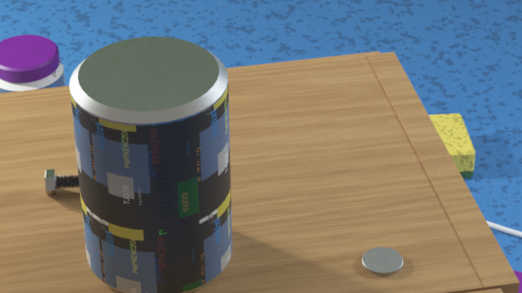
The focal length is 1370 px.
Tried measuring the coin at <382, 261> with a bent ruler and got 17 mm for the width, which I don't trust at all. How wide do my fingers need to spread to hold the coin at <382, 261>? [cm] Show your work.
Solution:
Distance ~ 68.5 cm
Edge pixels: (362, 261), (402, 261)
Span in the image = 402 - 362 = 40 px
Real span = distance * span in the image / focal length = 68.5 * 40 / 1370 = 2.0 cm
